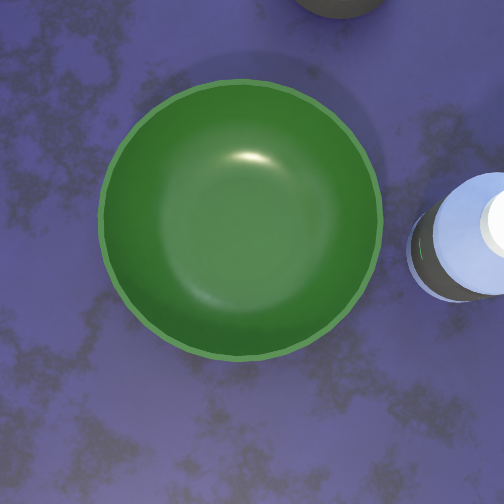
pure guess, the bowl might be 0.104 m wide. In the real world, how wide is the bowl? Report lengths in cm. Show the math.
Depth ≈ 44.7 cm
Opposite edges: (113, 157), (367, 283)
Span in the image = √((367 − 113)² + (283 − 157)²) = 284 px
Focal length ≈ 890 px
Real span = depth × span in the image / focal length = 44.7 × 284 / 890 = 14.3 cm
